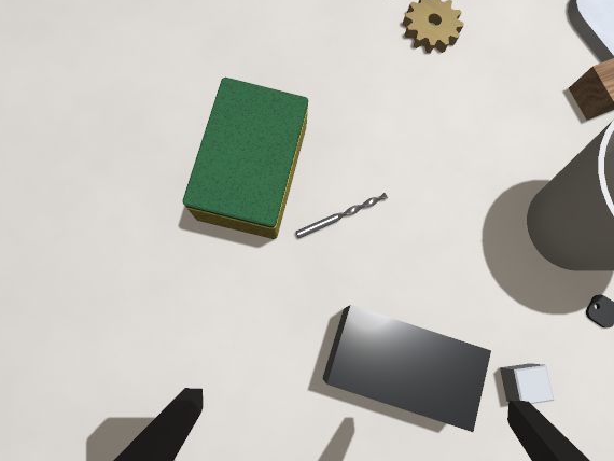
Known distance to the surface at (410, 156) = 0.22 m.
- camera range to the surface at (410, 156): 0.22 m
